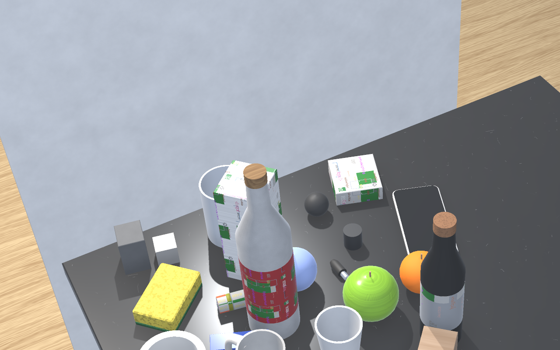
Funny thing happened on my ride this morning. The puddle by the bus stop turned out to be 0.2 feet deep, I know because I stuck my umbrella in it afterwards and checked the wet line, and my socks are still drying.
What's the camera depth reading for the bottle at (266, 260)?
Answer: 4.6 feet
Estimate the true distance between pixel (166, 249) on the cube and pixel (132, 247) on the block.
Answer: 0.2 feet
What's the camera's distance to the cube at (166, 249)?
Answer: 5.4 feet
